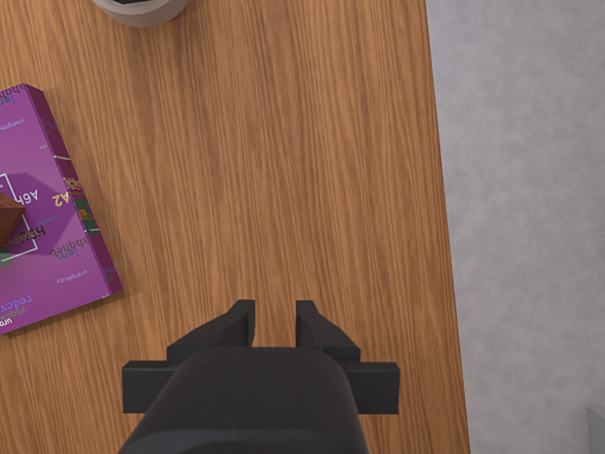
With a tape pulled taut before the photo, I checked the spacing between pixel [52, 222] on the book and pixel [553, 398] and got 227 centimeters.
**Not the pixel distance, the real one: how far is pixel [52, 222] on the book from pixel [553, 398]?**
Straight line: 227 centimeters.

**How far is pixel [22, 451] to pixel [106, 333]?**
18.6 centimeters

